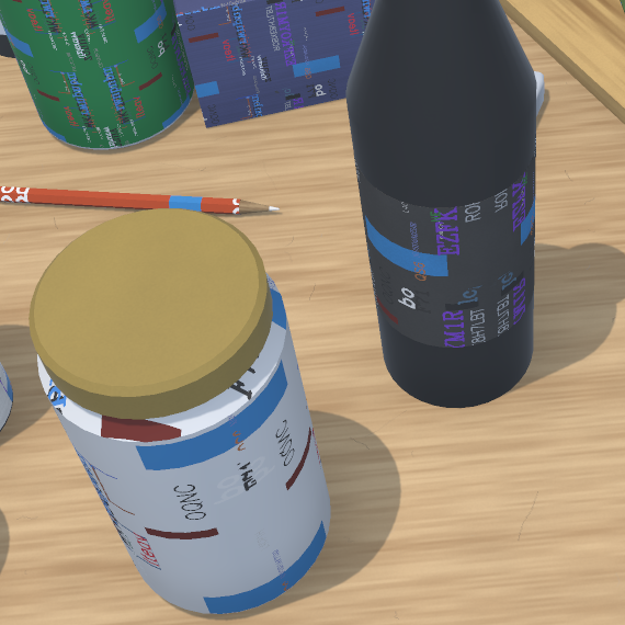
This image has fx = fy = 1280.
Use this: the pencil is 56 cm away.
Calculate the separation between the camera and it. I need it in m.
0.56 m.
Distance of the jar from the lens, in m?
0.345 m.
